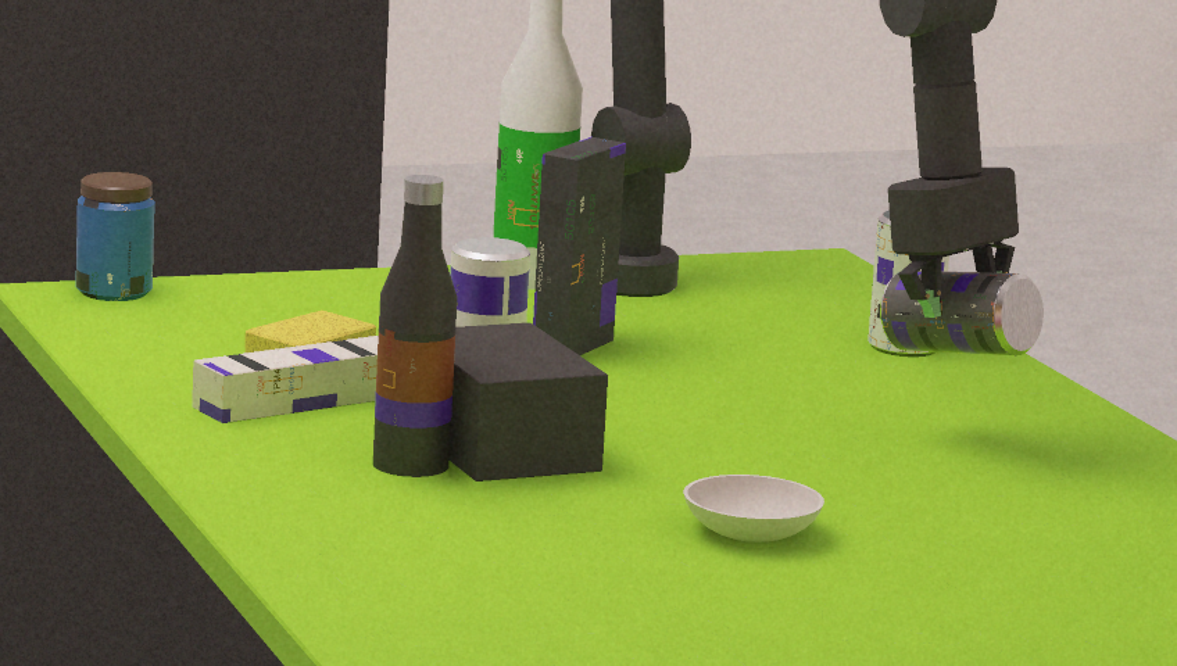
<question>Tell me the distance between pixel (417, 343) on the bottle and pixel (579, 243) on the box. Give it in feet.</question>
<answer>~1.2 ft</answer>
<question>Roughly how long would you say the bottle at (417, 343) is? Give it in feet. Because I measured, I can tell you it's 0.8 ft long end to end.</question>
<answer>0.8 ft</answer>
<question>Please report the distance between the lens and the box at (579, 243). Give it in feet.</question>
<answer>~10.6 ft</answer>
